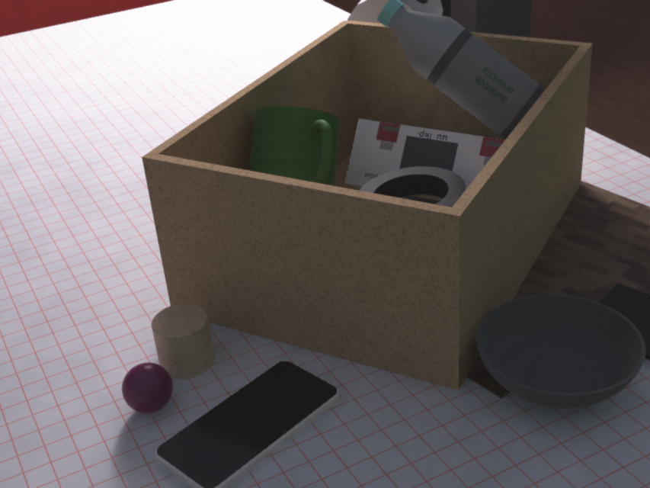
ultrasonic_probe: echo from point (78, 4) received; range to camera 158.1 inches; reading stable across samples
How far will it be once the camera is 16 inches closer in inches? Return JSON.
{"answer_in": 142.1}

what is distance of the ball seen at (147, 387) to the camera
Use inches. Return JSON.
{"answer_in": 29.7}

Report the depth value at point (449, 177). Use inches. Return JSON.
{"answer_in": 36.1}

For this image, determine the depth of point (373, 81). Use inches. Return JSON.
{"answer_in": 44.2}

